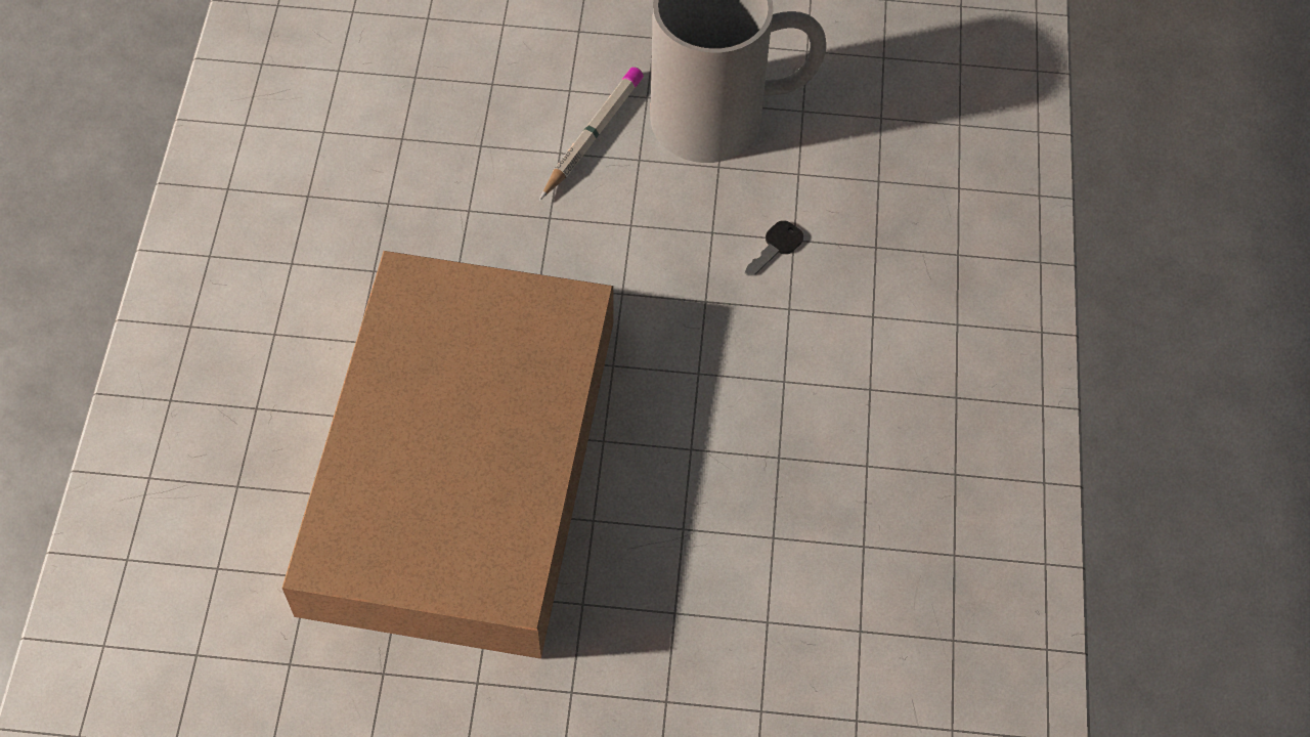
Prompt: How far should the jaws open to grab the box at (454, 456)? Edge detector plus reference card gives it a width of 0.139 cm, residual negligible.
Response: 0.139 cm can't be right. It looks like about 0.139 metres.

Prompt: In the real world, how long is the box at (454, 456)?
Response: Looks like 0.217 metres.

